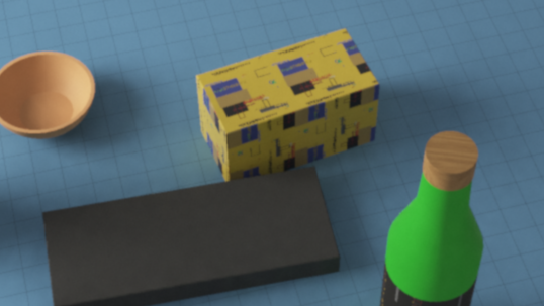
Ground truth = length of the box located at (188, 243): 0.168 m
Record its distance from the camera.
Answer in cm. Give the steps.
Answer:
Real size = 16.8 cm (your figure)
Opposite edges: (49, 267), (328, 217)
Size in the image = √((328 - 49)² + (267 - 217)²) = 283 px
Focal length ≈ 1230 px
Distance from the camera = focal length × real size / size in the image = 1230 × 16.8 / 283 = 73.0 cm
